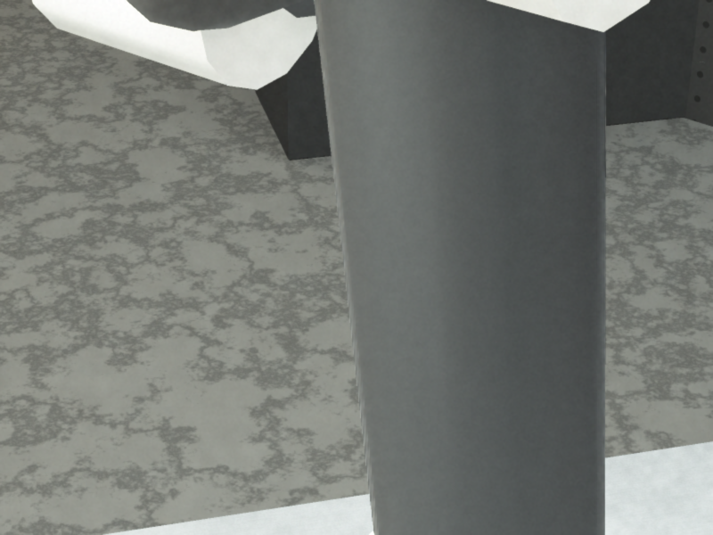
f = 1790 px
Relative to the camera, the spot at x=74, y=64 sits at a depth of 3.26 m.
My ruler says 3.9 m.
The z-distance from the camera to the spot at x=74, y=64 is 3.9 m.
